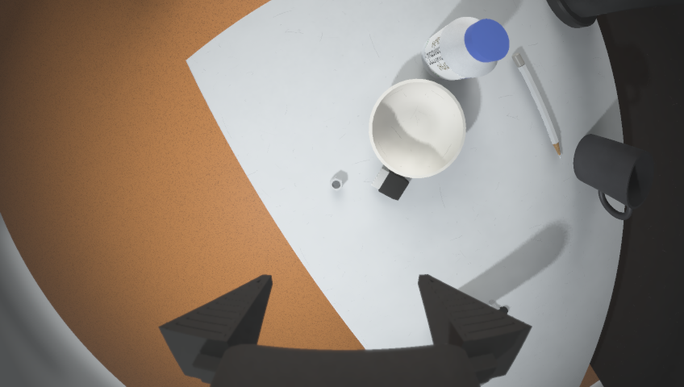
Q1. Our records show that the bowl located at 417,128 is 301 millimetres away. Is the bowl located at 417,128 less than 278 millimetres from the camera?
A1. No.

